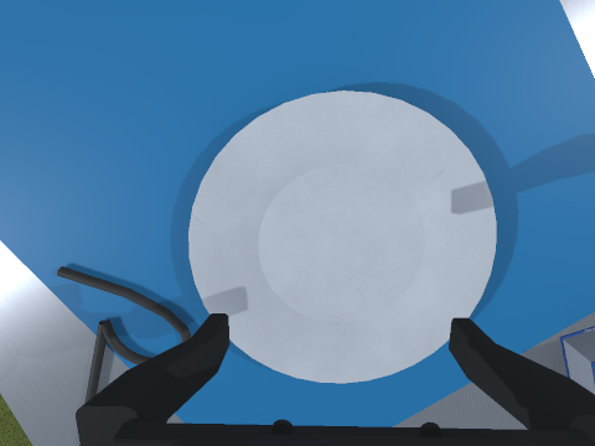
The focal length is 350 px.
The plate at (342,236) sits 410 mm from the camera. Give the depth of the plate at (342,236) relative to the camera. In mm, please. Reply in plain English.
It's 410 mm, as stated.
